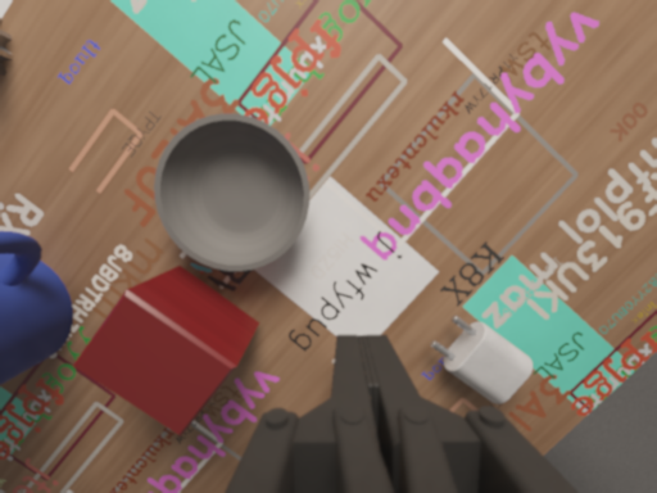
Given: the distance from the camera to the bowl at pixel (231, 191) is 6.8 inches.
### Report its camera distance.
6.8 inches

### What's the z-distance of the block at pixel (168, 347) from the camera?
5.4 inches

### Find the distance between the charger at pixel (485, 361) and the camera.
6.8 inches

